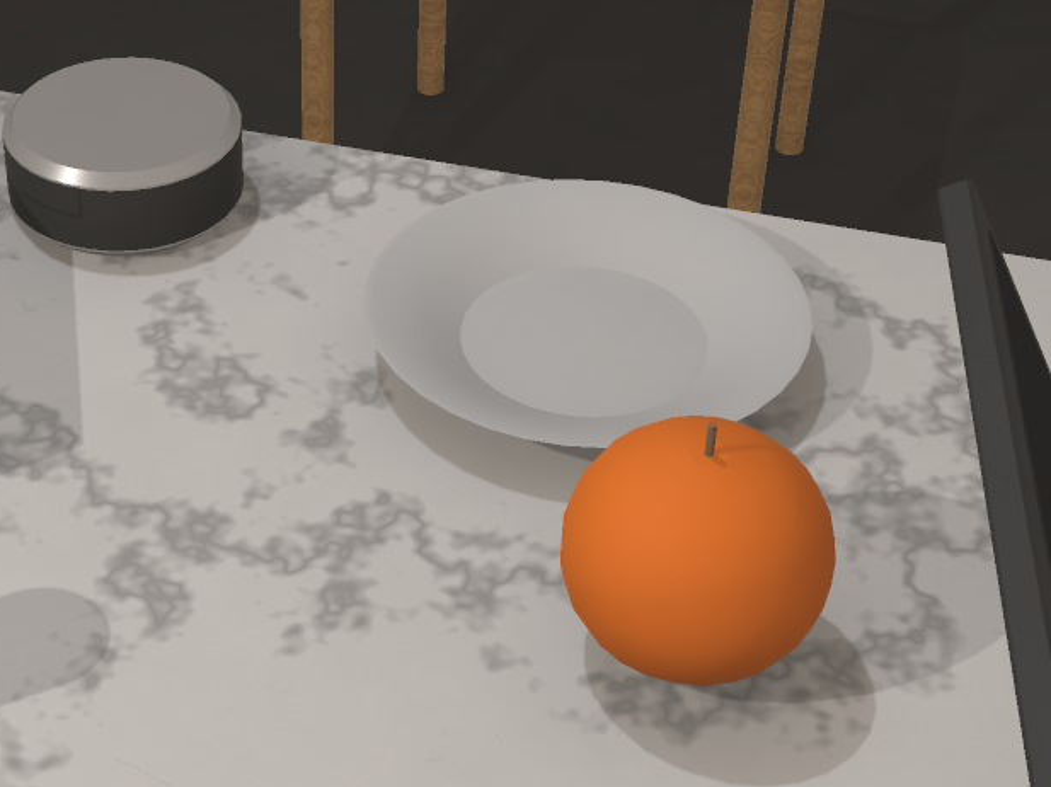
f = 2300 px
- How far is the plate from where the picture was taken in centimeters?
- 77.7 cm
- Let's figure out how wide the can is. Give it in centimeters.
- 8.2 cm
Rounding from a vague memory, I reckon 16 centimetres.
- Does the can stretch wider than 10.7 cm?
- no
